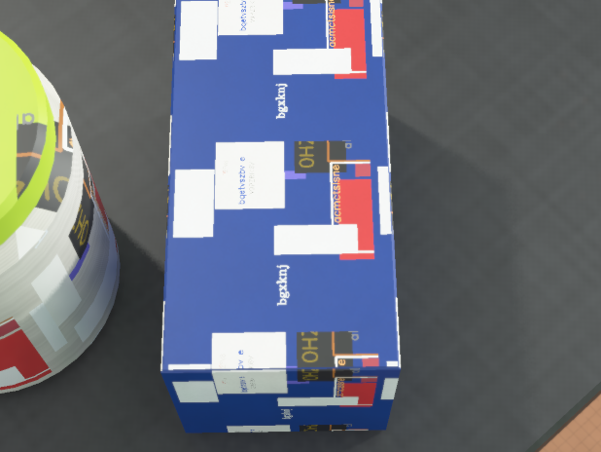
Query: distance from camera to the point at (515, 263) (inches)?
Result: 16.1 inches
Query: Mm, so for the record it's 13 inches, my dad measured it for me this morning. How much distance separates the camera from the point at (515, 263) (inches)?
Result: 13 inches
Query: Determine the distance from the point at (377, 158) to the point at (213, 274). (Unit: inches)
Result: 2 inches
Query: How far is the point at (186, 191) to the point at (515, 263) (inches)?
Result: 4.2 inches
